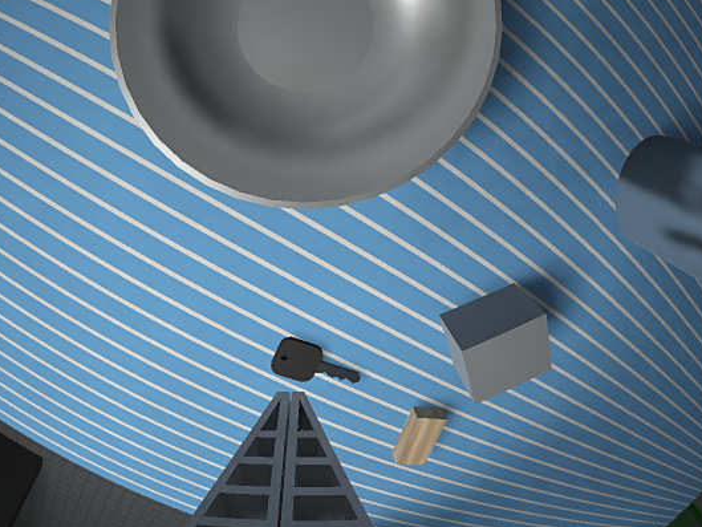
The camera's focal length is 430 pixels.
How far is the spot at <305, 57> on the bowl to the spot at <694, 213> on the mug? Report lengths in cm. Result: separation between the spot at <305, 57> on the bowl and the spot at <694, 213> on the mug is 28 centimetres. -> It comes to 28 centimetres.
